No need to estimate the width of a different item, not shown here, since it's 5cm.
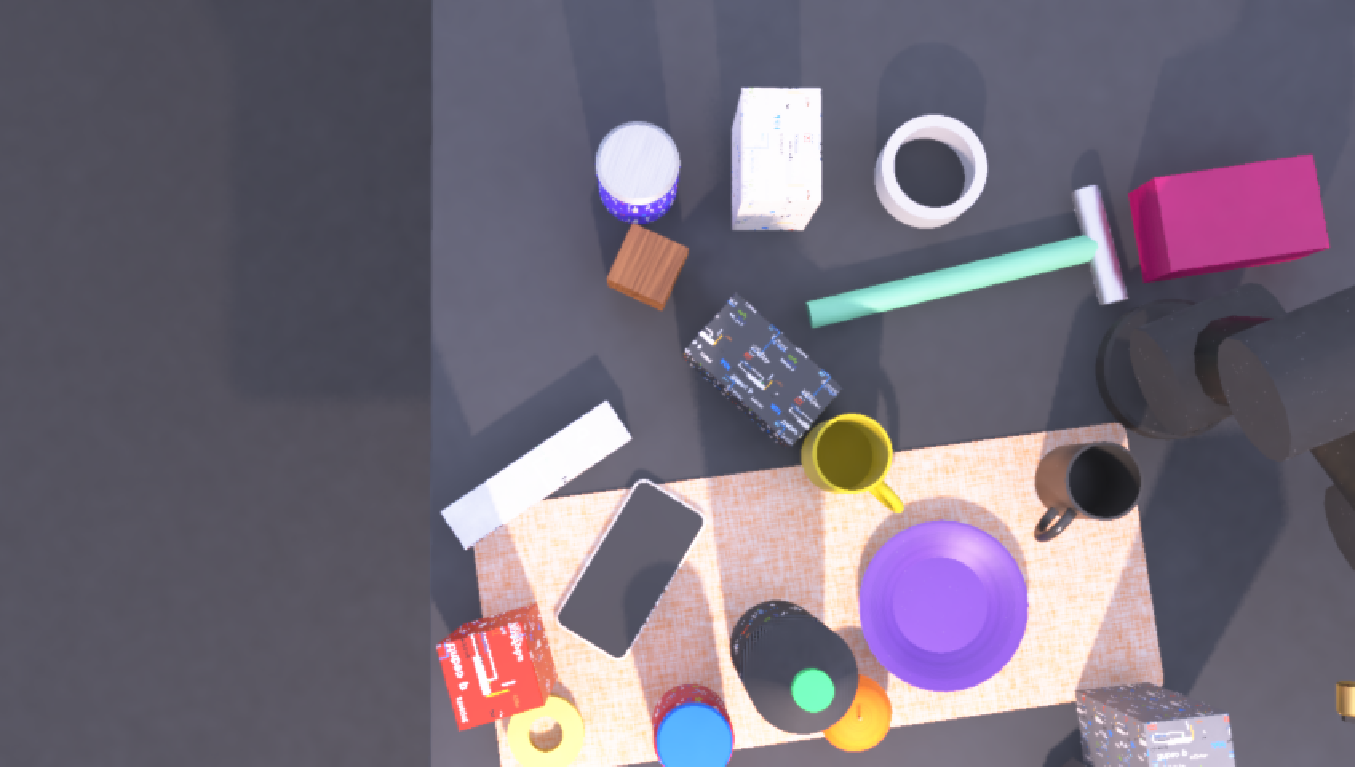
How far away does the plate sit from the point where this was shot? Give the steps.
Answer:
Real size ≈ 15.7 cm
Edges: (858, 606), (1028, 606)
Size in pixels = 1028 - 858 = 170 px
Focal length ≈ 1560 px
Distance = focal length × real size / size in pixels = 1560 × 15.7 / 170 = 144.1 cm
